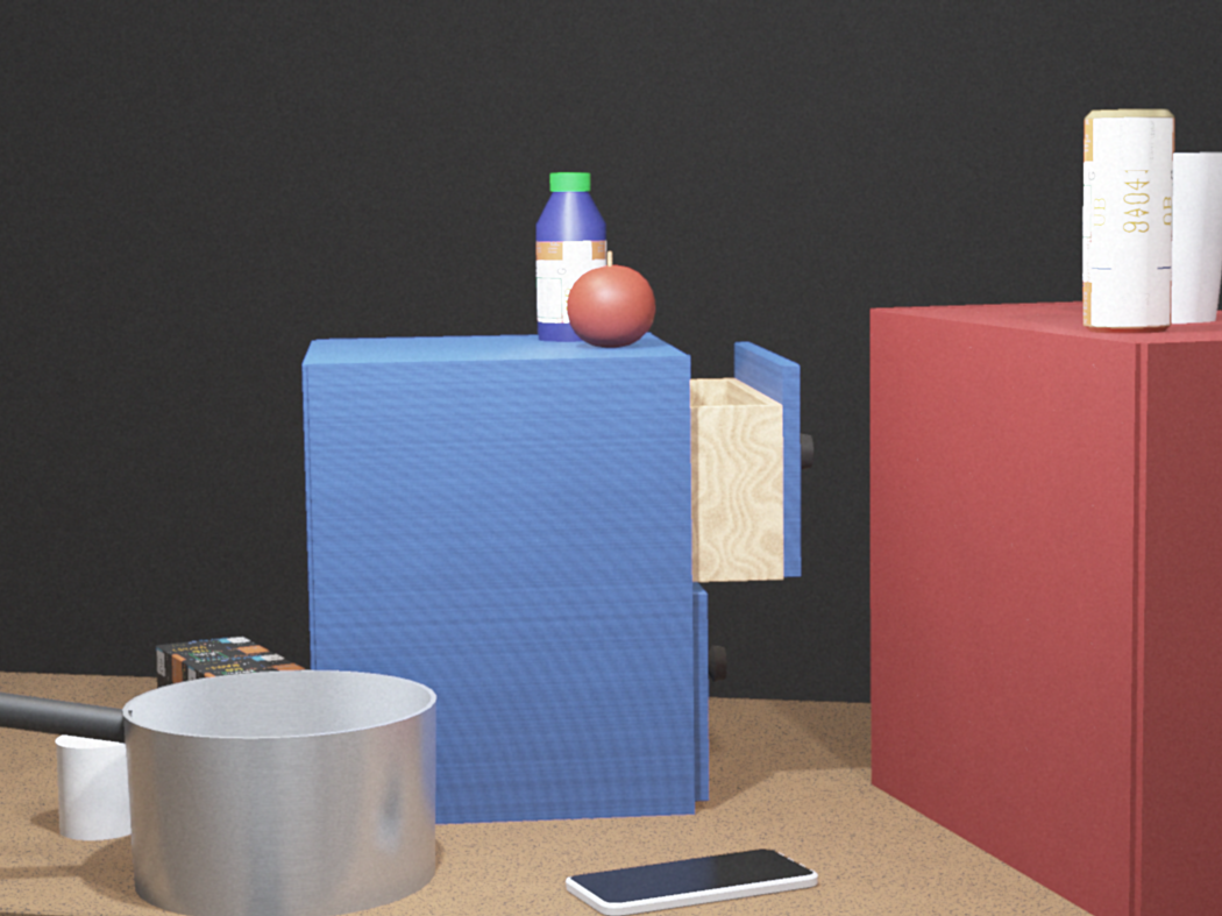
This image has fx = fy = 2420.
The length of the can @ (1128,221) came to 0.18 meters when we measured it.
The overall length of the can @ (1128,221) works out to 0.18 meters.
